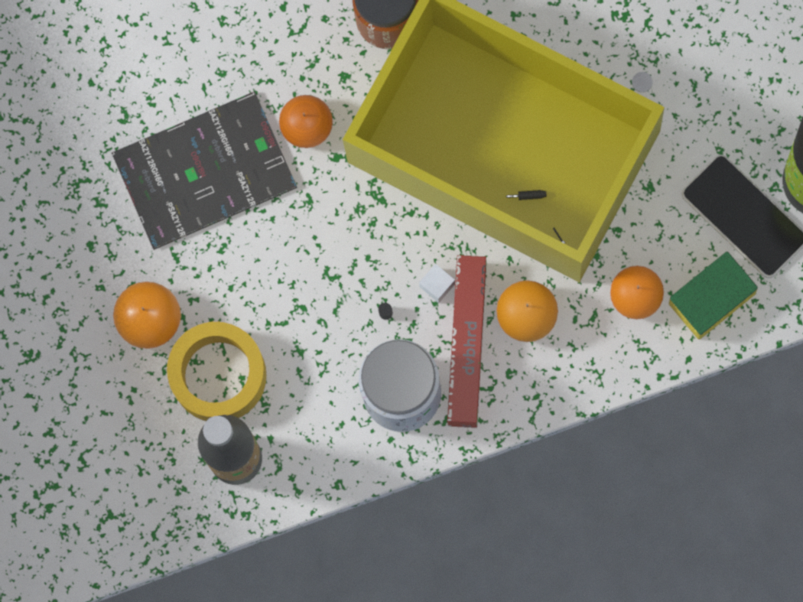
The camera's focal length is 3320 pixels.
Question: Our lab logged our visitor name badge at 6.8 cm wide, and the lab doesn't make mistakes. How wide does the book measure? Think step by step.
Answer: Depth ≈ 380.0 cm
Edges: (183, 122), (225, 219)
Apparent size = √((225 - 183)² + (219 - 122)²) = 106 px
Physical size = depth · apparent size / focal length = 380.0 · 106 / 3320 = 12.1 cm
